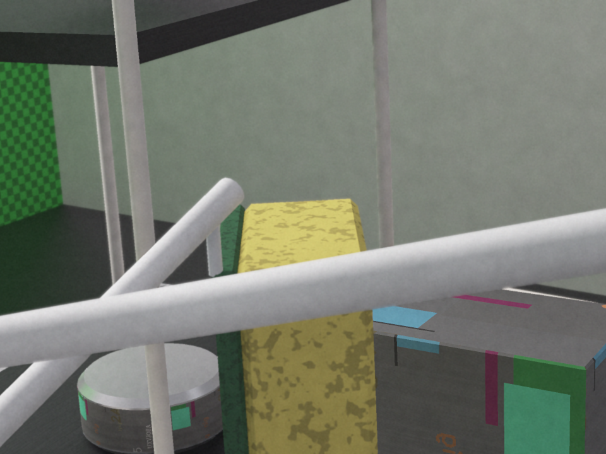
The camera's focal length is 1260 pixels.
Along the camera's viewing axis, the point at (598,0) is 3031 mm out.
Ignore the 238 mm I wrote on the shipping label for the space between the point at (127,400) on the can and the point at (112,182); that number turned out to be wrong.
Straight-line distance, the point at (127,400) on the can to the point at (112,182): 249 mm.
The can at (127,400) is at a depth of 675 mm.
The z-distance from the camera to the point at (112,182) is 887 mm.
